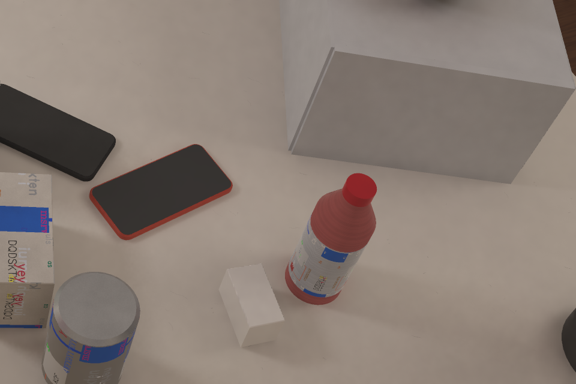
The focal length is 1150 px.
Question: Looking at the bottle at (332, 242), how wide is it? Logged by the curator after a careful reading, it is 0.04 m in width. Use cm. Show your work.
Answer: Actual size ≈ 4.0 cm (given)
There's nothing to calculate: the width is 4.0 cm.
